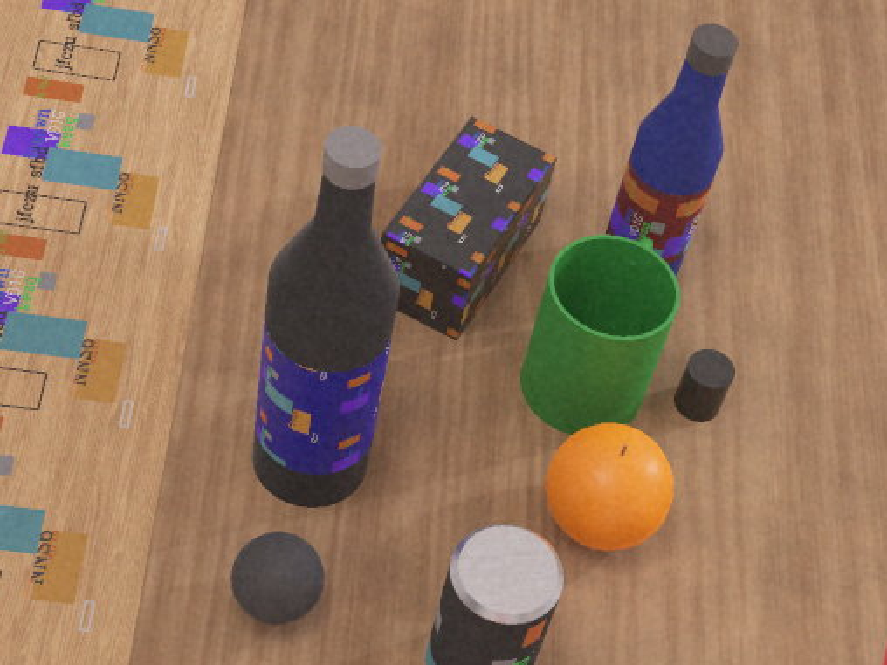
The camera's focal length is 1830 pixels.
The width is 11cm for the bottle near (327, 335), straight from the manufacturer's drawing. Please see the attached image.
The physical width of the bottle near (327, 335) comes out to 11cm.
